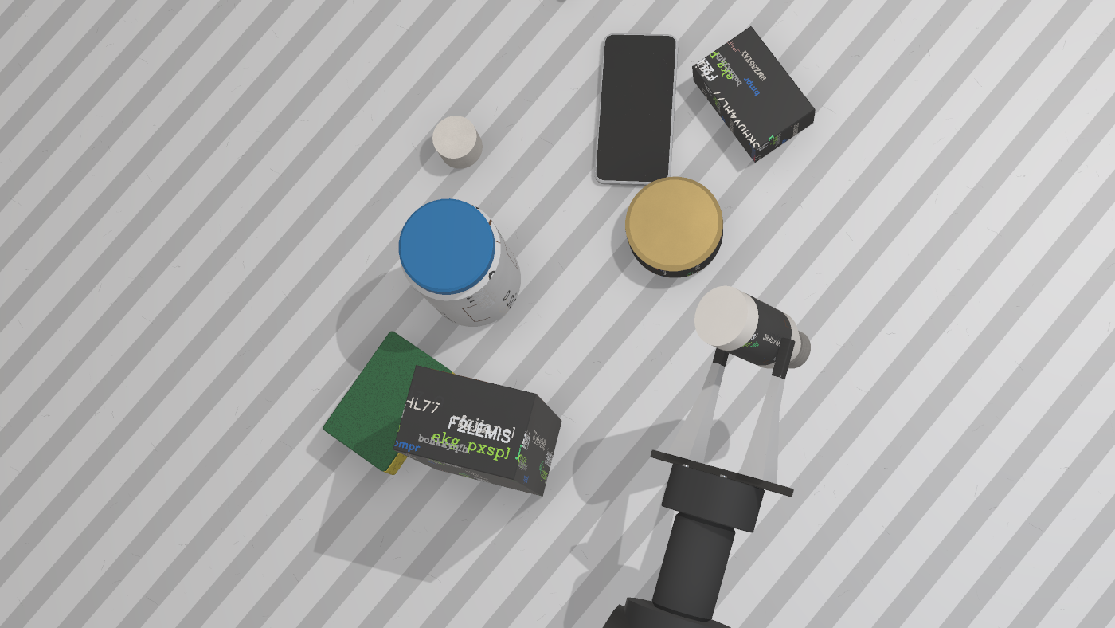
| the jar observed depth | 116.9 centimeters |
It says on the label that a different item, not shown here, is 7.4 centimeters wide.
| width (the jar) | 8.3 centimeters |
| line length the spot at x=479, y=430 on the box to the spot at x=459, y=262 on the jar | 14.4 centimeters |
